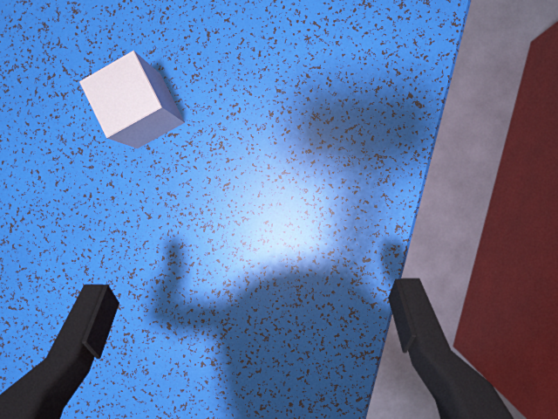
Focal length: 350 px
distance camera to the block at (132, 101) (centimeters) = 17.2
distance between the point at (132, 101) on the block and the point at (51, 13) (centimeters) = 9.8
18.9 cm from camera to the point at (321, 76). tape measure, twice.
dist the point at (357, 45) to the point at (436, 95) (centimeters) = 4.9
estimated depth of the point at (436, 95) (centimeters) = 18.3
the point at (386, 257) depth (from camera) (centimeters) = 18.6
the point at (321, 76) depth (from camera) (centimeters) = 18.9
